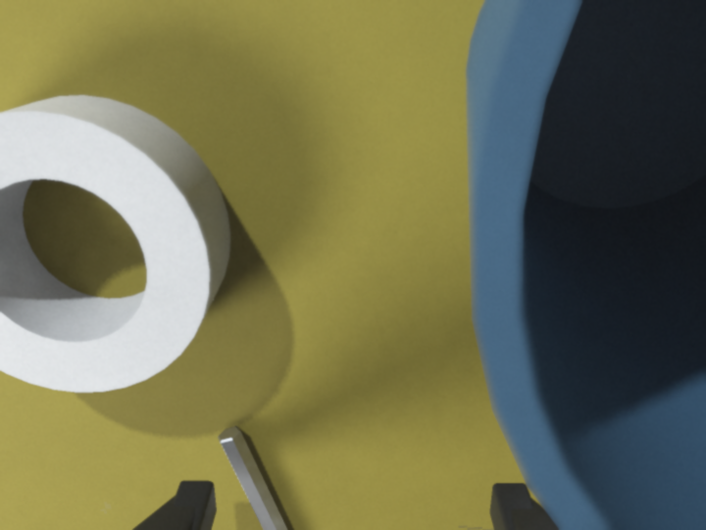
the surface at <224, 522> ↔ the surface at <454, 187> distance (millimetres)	104
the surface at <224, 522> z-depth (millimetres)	161
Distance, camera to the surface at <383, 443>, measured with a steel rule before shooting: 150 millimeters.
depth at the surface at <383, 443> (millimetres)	150
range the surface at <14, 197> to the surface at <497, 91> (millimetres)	115
